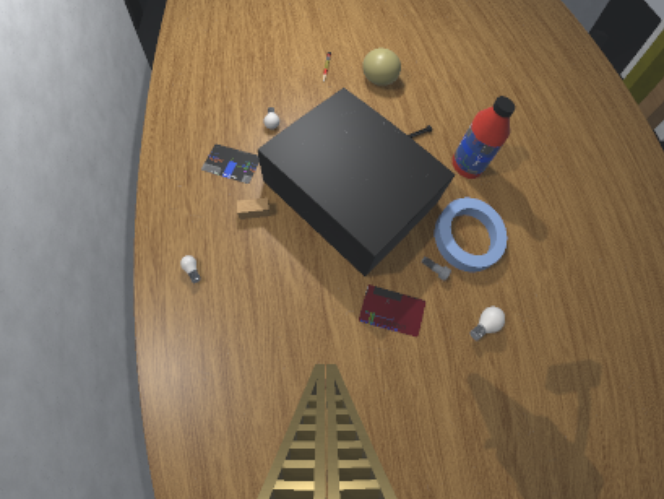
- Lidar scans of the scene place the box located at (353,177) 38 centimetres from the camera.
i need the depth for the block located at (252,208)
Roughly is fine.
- 42 centimetres
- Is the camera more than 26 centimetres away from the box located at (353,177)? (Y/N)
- Y
